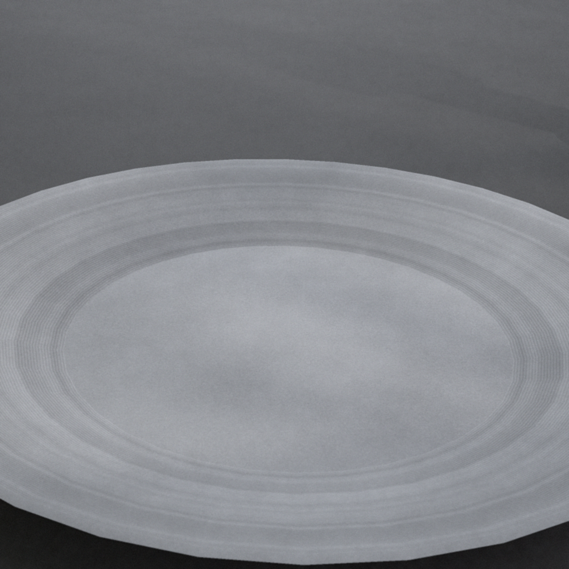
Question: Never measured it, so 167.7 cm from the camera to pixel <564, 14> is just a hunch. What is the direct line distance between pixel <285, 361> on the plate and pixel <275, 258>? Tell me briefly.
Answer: My estimate is 7.6 cm.

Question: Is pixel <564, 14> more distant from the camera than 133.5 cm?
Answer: No.

